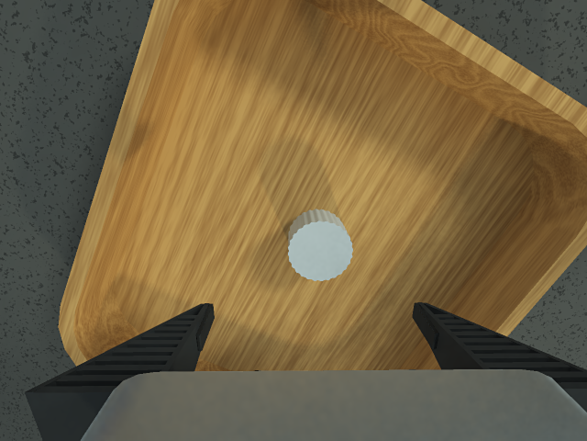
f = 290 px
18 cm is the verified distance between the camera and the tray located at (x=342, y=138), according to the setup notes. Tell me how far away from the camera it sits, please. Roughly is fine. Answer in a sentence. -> The depth at the tray located at (x=342, y=138) is 18 cm.
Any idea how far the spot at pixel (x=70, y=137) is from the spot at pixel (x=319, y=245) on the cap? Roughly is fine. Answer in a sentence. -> A straight line from the spot at pixel (x=319, y=245) on the cap to the spot at pixel (x=70, y=137) would be 17 cm long.
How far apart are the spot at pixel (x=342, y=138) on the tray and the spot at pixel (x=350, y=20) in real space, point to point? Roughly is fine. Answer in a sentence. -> Taking depth into account, the spot at pixel (x=342, y=138) on the tray and the spot at pixel (x=350, y=20) are 6 cm apart.
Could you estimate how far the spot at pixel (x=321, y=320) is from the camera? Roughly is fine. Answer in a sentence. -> The spot at pixel (x=321, y=320) has a depth from the camera of 22 cm.
